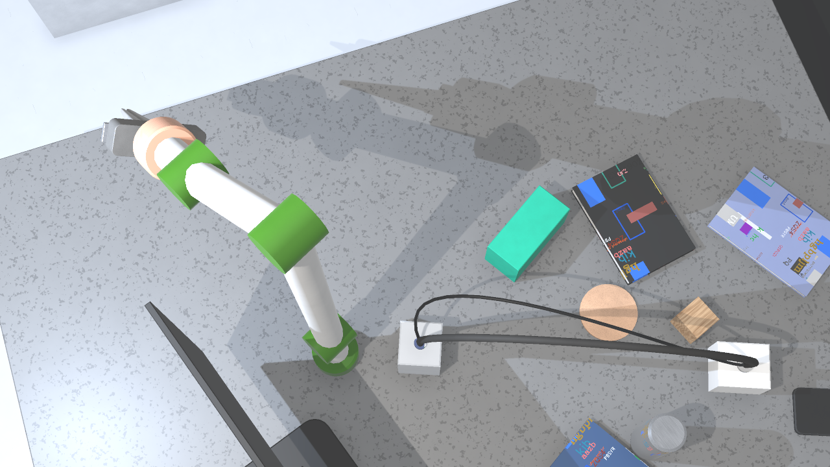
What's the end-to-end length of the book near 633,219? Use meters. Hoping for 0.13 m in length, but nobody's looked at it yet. 0.17 m
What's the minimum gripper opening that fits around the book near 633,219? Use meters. 0.12 m
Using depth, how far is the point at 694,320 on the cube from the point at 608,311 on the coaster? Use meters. 0.13 m
